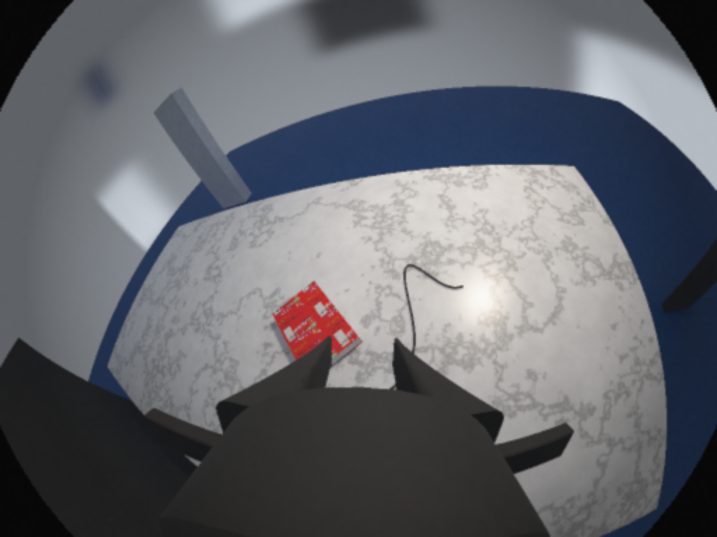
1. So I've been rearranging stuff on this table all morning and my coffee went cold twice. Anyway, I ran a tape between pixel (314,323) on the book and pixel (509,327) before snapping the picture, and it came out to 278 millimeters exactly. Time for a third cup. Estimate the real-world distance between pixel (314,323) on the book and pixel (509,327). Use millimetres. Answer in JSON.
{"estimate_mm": 278}
